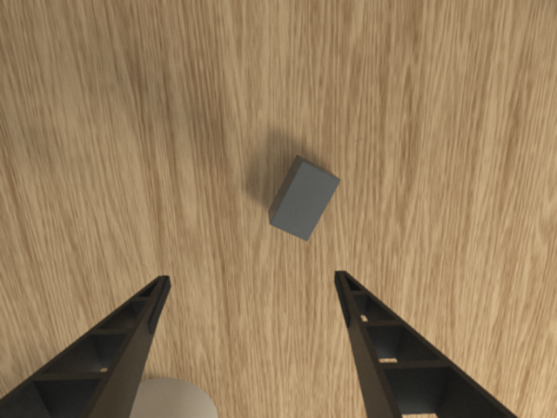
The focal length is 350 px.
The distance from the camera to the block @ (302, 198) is 0.212 m.
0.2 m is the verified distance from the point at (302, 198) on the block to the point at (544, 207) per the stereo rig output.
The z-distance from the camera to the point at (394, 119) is 0.245 m.
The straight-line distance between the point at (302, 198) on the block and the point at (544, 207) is 0.2 m.
